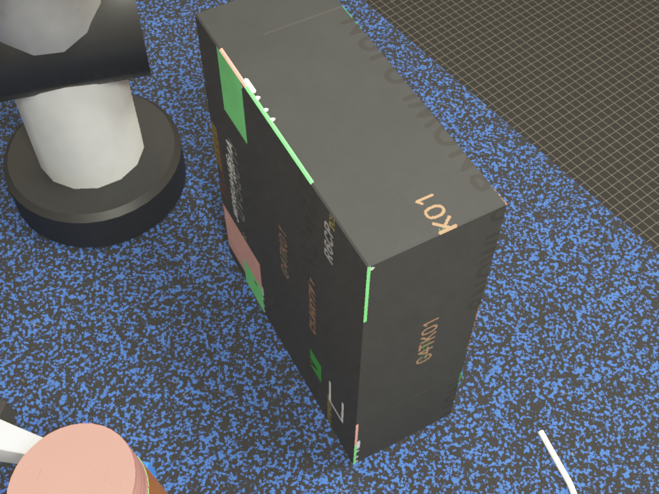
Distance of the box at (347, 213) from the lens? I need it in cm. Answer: approximately 36.3 centimetres
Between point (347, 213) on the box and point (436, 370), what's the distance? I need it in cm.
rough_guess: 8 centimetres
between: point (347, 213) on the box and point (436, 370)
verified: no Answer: approximately 13.9 centimetres
